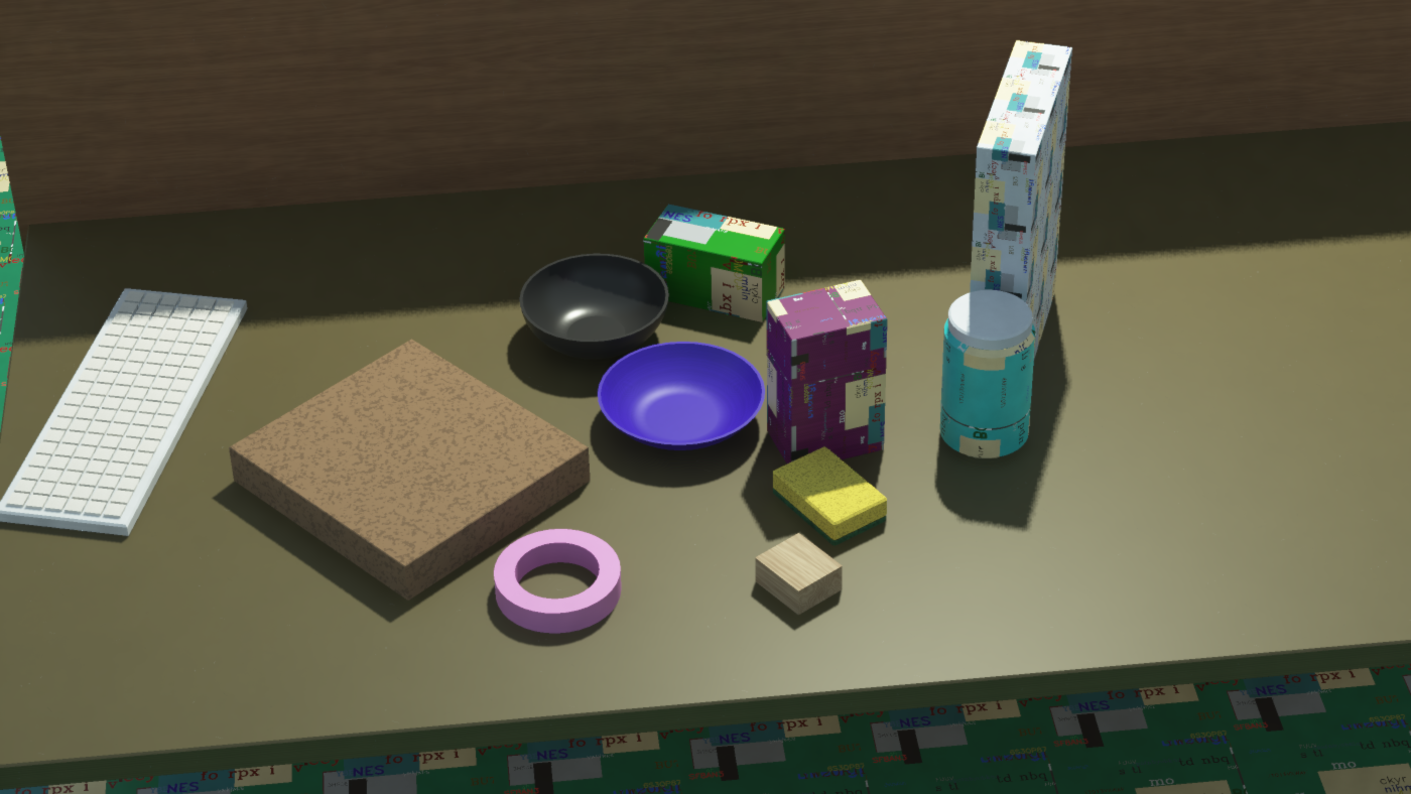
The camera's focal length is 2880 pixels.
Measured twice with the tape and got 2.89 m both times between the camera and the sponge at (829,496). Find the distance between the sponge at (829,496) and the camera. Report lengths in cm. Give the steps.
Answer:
Depth = 289.0 cm (your figure)
So the depth is 289.0 cm.
